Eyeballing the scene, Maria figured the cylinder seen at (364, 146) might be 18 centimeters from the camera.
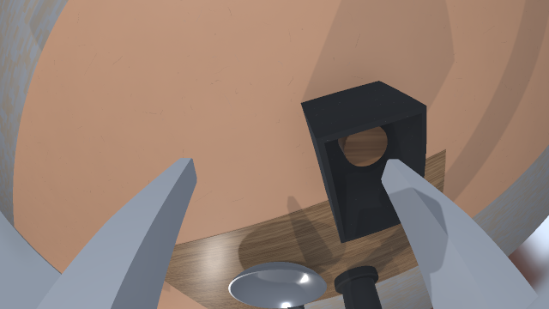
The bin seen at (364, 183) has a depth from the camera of 24 centimeters.
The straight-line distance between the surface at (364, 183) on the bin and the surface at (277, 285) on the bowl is 27 centimeters.
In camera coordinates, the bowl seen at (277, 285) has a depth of 37 centimeters.
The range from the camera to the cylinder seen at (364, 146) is 20 centimeters.
